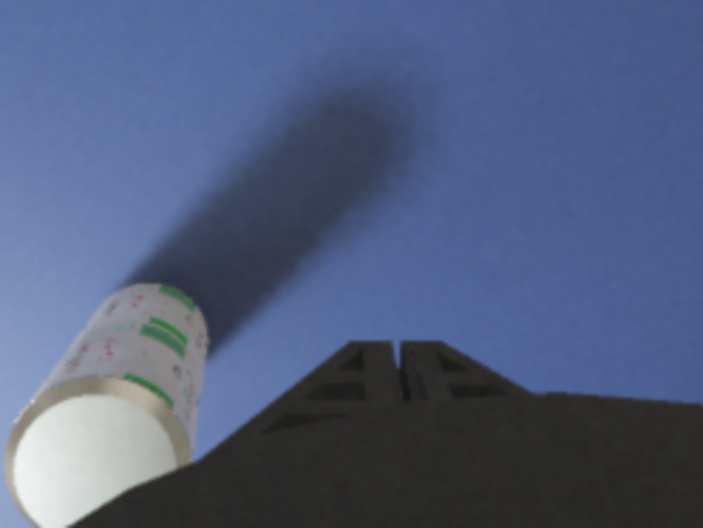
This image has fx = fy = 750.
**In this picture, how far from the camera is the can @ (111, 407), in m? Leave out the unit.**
0.21

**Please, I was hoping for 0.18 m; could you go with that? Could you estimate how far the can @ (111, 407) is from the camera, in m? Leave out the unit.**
0.21

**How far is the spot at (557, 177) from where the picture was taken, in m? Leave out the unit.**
0.36

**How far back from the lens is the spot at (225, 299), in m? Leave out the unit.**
0.35

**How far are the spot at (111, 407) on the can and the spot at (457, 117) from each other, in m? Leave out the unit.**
0.21

